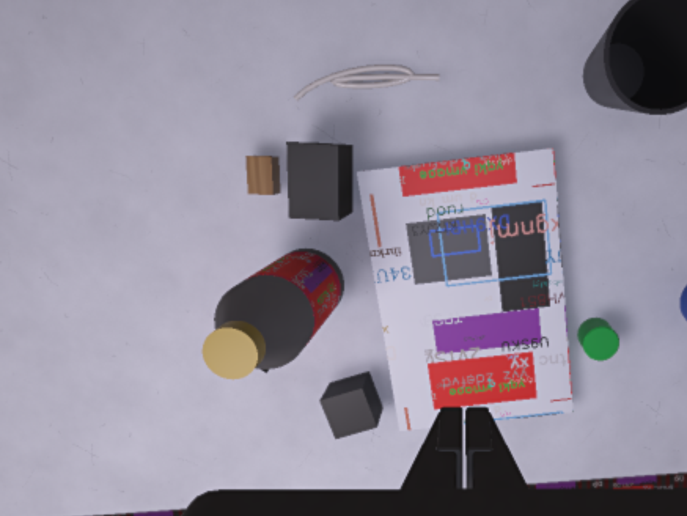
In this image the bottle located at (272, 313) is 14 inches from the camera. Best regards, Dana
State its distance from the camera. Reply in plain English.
The camera is 14 inches from the bottle located at (272, 313).
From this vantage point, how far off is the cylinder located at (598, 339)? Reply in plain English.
The camera is 16.5 inches from the cylinder located at (598, 339).
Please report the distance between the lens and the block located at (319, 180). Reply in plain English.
The depth is 16.4 inches.
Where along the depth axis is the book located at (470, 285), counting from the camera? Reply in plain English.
17.4 inches from the camera.
